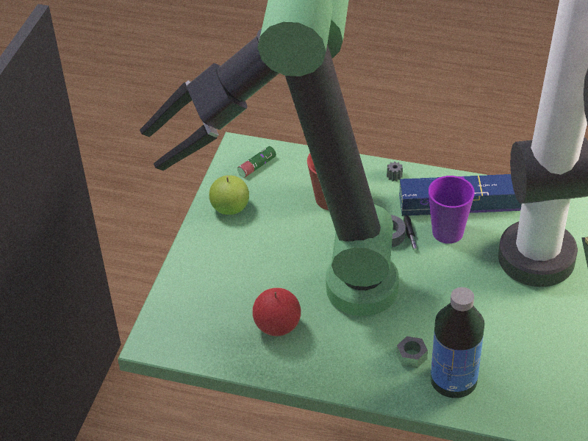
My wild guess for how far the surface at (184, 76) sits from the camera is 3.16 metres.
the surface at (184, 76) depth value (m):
3.28
